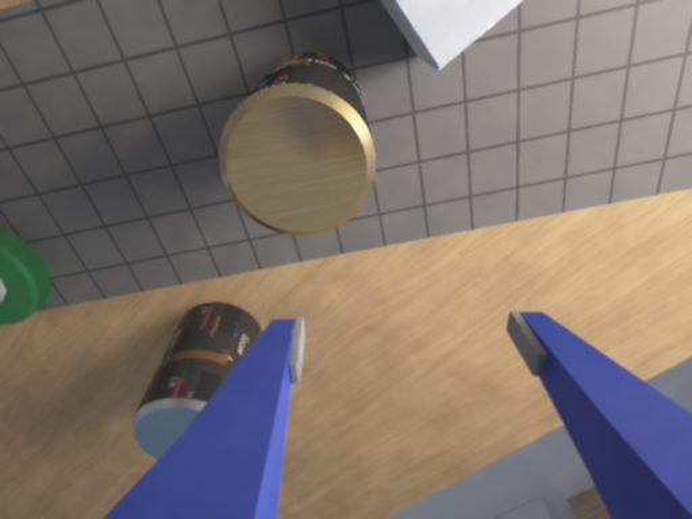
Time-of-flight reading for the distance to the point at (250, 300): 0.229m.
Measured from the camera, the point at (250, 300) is 0.229m away.
